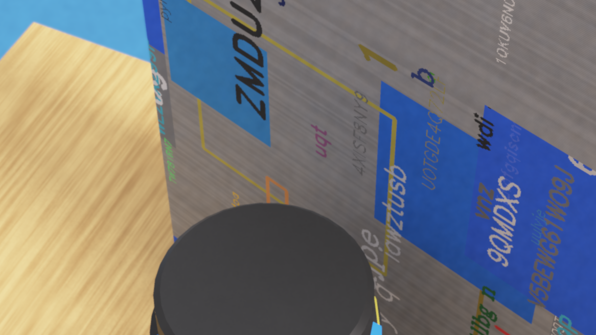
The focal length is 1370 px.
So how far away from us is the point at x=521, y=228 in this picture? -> ~370 millimetres
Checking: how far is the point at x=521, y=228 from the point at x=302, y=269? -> ~61 millimetres
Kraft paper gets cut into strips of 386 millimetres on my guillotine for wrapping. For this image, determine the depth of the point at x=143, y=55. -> ~1879 millimetres
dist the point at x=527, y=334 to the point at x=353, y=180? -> ~69 millimetres
